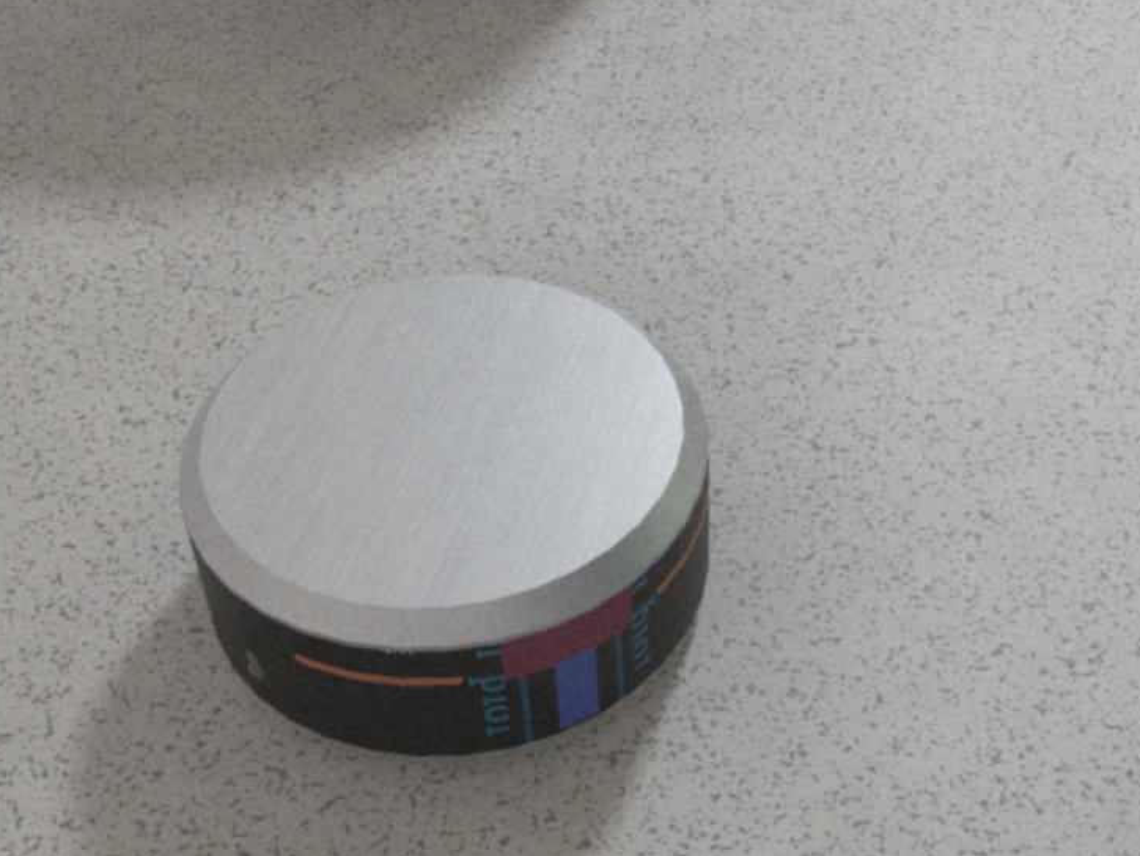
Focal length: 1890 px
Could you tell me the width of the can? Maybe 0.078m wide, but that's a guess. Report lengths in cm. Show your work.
Distance ≈ 29.5 cm
Edge pixels: (184, 516), (708, 516)
Size in pixels = 708 − 184 = 524 px
True size = distance × size in pixels / focal length = 29.5 × 524 / 1890 = 8.2 cm
